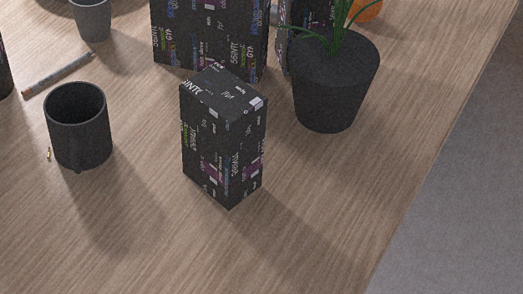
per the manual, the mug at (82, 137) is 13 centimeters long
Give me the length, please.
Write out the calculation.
Real size = 13.0 cm (your figure)
There's nothing to calculate: the length is 13.0 cm.
